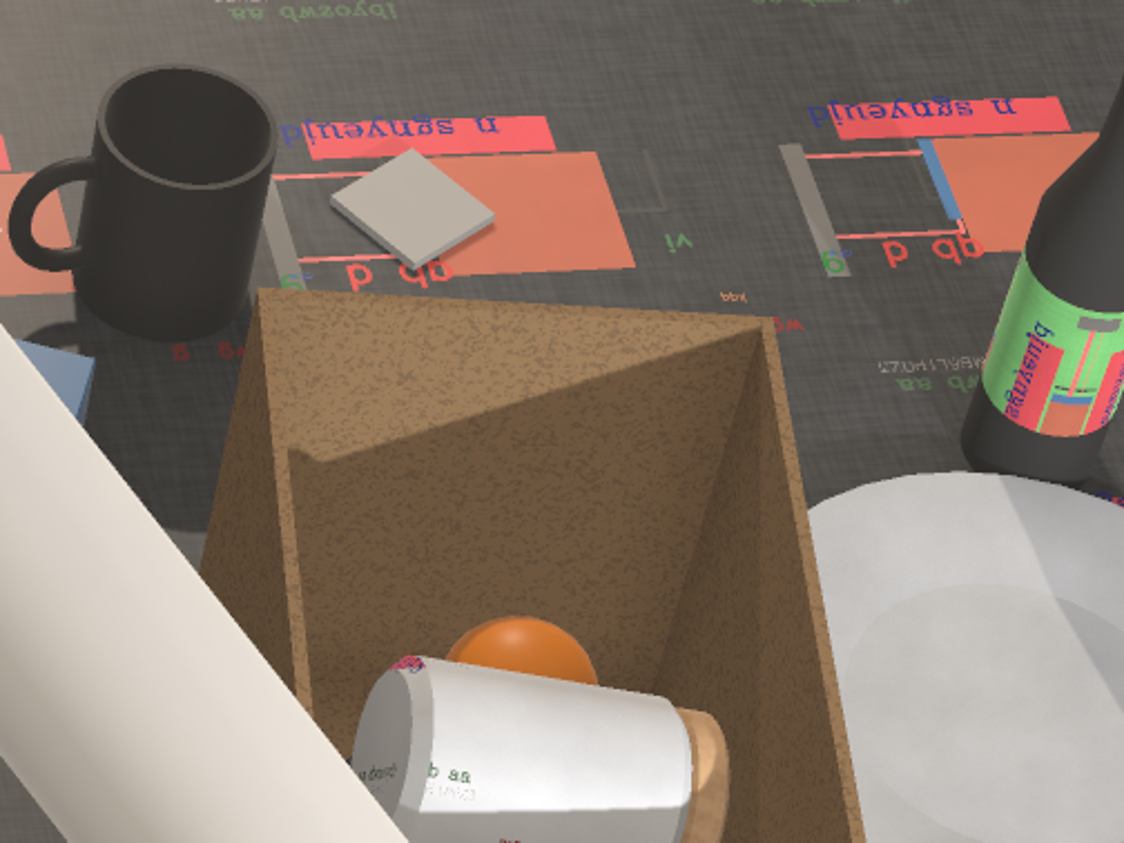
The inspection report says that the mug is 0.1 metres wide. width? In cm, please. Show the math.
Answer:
Physical size = 10.0 cm (your figure)
So the width is 10.0 cm.
